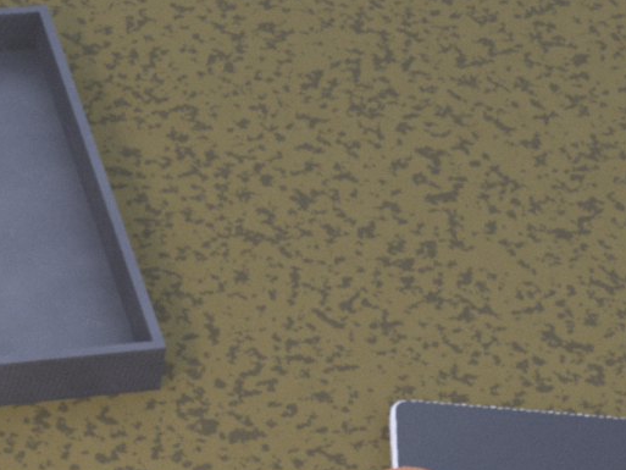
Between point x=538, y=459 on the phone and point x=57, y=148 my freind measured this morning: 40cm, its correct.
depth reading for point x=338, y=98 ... 245cm
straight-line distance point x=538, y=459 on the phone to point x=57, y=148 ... 40cm
